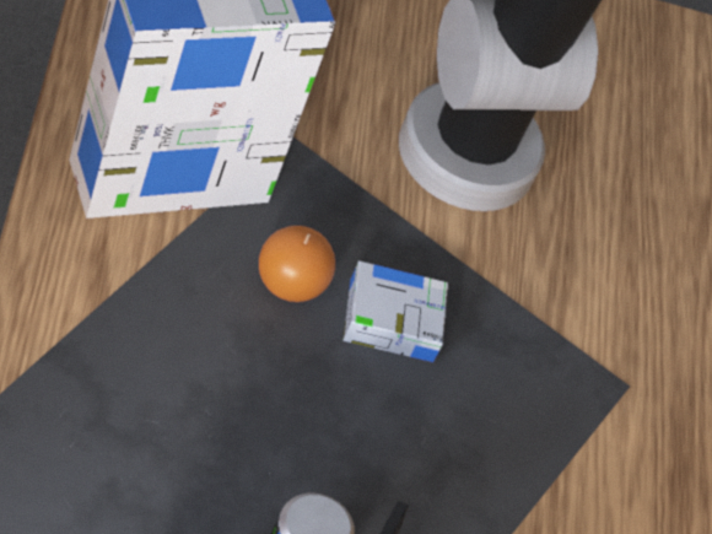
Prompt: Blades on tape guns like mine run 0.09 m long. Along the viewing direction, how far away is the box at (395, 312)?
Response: 1.66 m

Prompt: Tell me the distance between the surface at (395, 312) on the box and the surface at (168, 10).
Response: 0.32 m

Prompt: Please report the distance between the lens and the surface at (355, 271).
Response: 1.69 m

